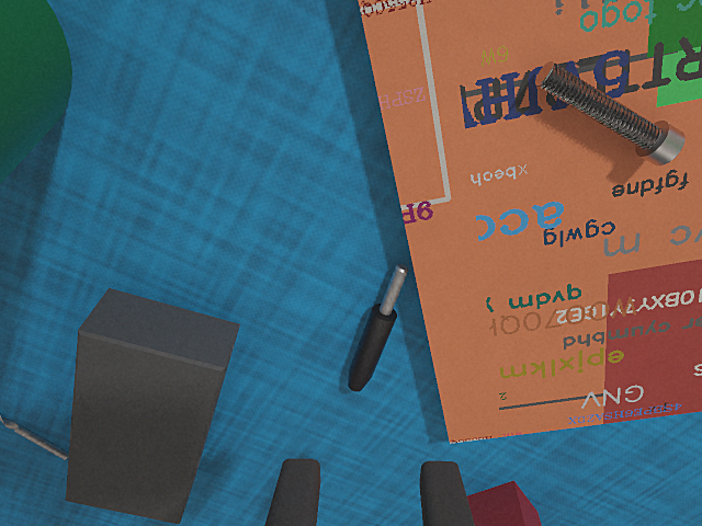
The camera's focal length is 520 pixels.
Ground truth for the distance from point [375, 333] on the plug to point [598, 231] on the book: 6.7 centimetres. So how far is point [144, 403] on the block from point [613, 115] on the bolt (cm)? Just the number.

14.5

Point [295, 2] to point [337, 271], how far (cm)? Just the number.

7.1

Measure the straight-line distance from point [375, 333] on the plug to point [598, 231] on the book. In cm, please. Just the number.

6.7

